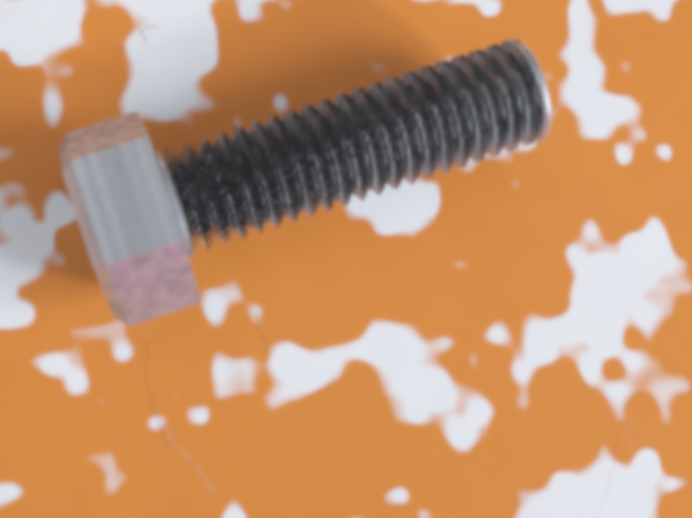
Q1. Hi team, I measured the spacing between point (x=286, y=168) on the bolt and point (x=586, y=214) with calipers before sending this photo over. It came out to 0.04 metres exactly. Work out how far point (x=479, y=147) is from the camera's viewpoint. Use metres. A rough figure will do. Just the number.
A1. 0.12

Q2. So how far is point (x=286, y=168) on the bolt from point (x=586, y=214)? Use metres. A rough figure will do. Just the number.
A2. 0.04

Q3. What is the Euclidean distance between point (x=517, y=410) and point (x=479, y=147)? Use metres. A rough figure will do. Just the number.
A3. 0.03

